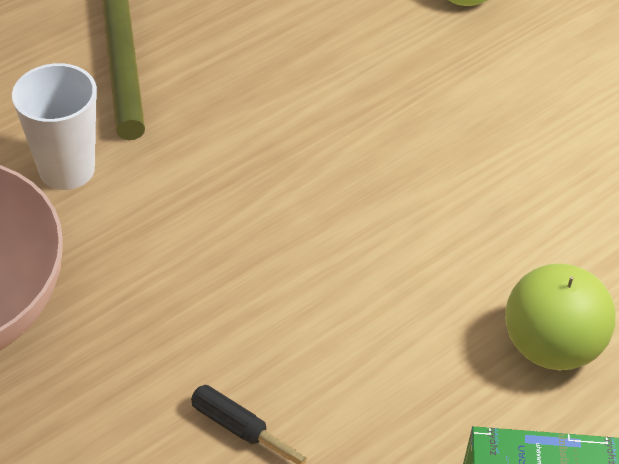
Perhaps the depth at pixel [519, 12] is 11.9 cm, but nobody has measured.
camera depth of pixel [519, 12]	122.2 cm
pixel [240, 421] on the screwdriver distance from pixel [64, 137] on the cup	27.6 cm
